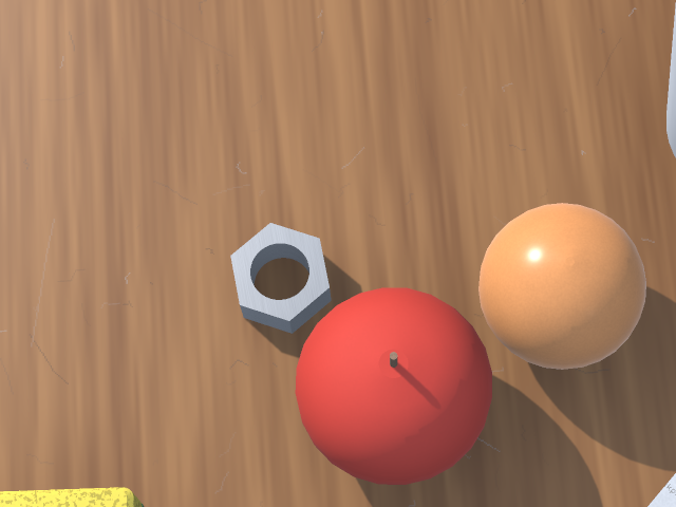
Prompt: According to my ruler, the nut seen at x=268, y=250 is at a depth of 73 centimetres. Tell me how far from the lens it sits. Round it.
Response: 73 centimetres.

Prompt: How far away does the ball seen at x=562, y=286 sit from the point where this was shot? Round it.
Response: 67 centimetres.

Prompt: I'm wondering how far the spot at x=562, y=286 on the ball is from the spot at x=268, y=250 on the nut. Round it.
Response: 13 centimetres.

